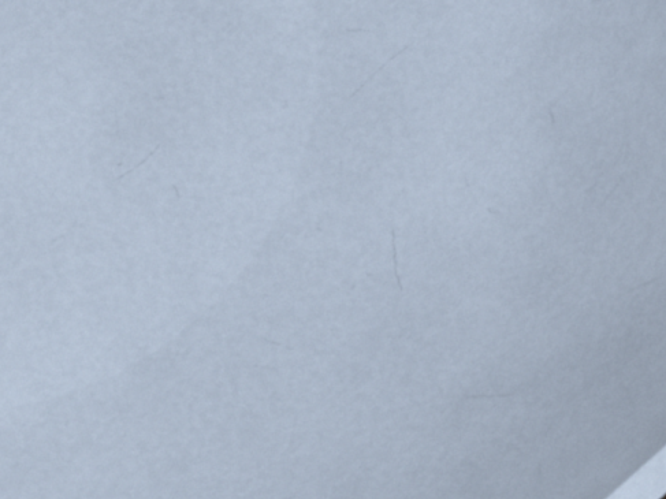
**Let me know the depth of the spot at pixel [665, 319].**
461 millimeters

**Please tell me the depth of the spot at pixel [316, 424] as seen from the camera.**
487 millimeters

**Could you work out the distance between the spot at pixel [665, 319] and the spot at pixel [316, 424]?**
43 millimeters

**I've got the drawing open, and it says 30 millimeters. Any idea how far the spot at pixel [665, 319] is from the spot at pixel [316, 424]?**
30 millimeters

